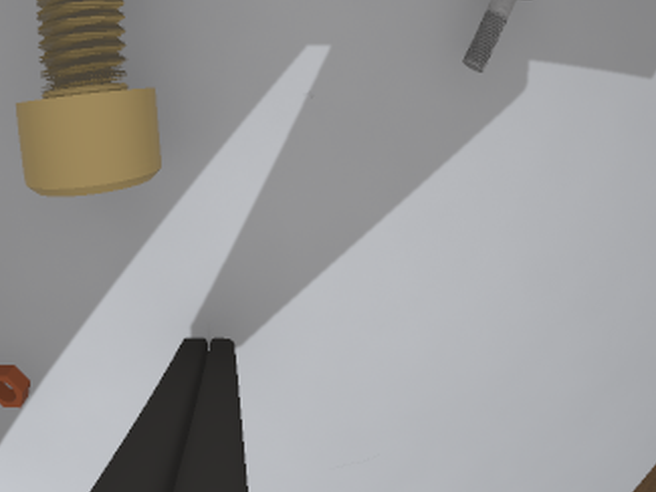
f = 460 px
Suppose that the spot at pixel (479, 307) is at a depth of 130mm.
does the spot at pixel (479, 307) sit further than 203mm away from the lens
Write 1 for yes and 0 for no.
0
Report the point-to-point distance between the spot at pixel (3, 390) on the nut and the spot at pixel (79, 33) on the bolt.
115mm
